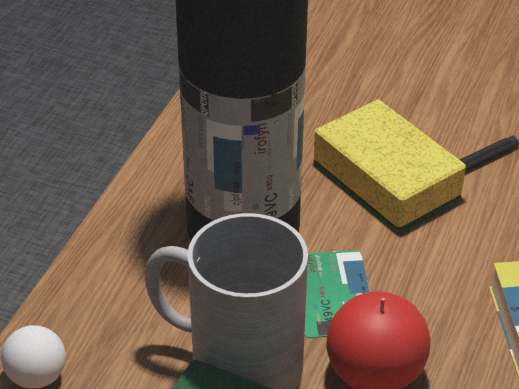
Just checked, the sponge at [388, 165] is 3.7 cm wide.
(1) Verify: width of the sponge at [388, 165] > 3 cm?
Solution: yes
